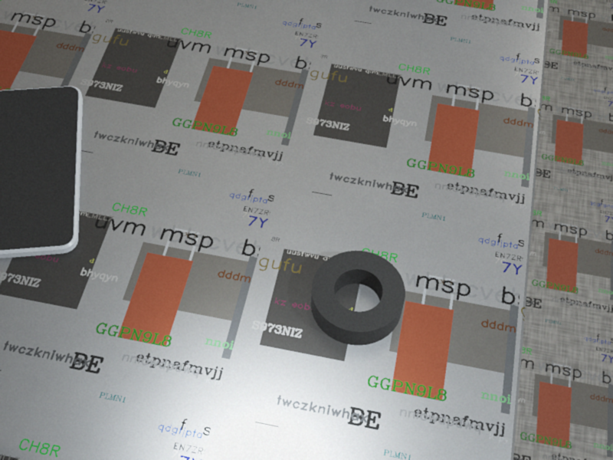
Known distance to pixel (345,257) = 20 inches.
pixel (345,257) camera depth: 20 inches.
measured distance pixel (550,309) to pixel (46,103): 34 inches.
